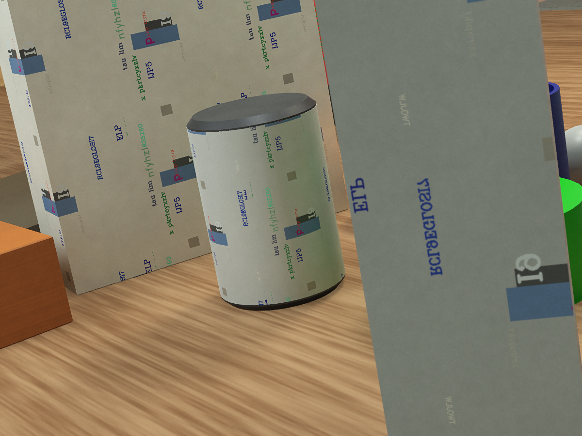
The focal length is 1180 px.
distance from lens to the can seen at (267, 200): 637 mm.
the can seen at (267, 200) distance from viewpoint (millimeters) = 637
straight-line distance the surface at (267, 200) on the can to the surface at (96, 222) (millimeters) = 156
